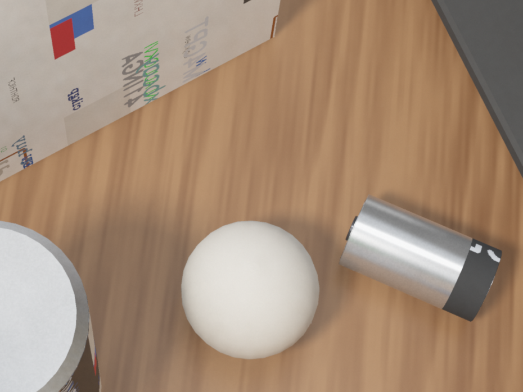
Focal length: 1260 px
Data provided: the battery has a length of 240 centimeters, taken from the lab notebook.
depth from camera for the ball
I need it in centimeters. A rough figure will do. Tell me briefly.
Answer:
49 centimeters, roughly.
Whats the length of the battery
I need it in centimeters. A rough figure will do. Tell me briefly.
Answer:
Roughly 6 centimeters. The 240 centimeters figure must have the wrong number or unit.
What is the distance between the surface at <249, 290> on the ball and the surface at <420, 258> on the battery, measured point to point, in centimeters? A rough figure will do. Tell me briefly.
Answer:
Straight line: 8 centimeters.
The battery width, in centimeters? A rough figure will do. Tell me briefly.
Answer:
Probably around 3 centimeters.
